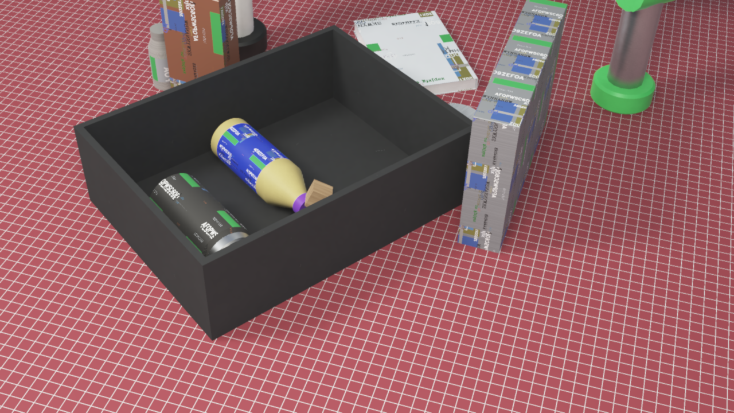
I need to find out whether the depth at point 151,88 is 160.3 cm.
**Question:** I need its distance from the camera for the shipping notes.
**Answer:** Roughly 142.2 cm.

